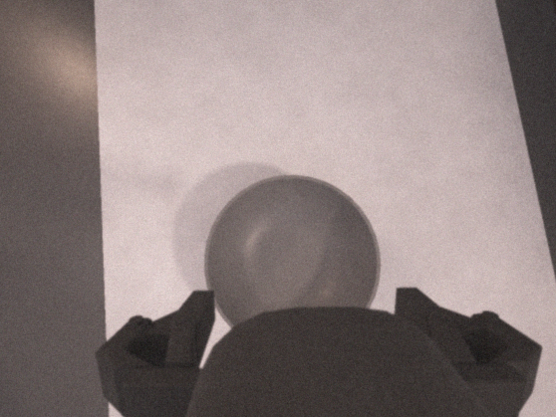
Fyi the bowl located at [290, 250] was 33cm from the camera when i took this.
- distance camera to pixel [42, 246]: 34cm
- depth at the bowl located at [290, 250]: 33cm
